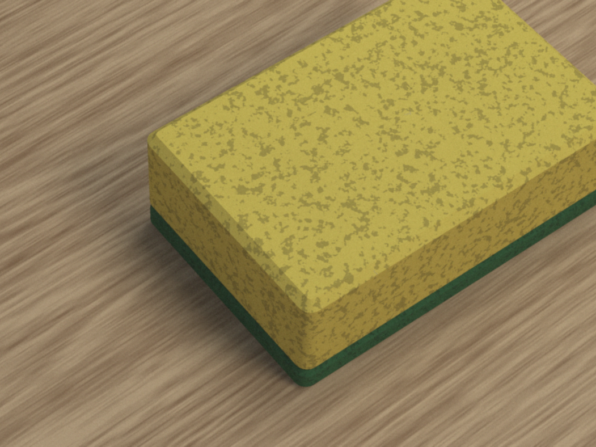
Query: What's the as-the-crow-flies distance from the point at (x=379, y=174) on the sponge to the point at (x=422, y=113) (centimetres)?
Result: 2 cm.
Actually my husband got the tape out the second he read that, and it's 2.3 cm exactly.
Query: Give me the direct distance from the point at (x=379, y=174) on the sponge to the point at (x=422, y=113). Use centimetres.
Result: 2.3 cm.
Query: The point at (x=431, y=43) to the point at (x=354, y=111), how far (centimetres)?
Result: 3.1 cm.
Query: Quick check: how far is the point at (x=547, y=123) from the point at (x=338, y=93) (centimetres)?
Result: 5.4 cm.
